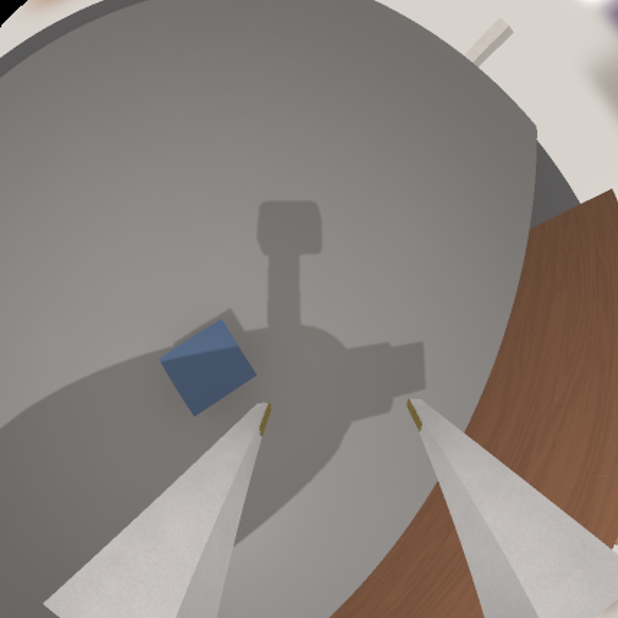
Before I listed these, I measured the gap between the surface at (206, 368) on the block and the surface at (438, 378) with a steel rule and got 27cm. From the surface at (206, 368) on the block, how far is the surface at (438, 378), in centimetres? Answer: 27 cm.
